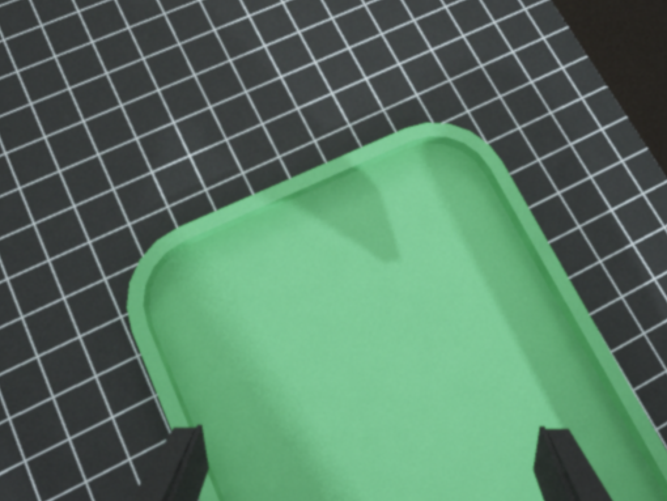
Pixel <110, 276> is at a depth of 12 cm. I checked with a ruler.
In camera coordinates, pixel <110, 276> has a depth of 12 cm.
